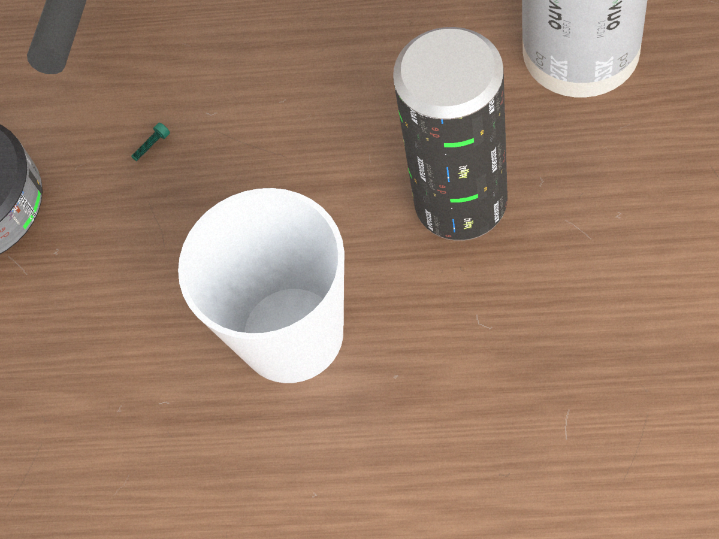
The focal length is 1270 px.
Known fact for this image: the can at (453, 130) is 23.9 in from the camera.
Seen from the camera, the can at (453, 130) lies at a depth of 23.9 in.
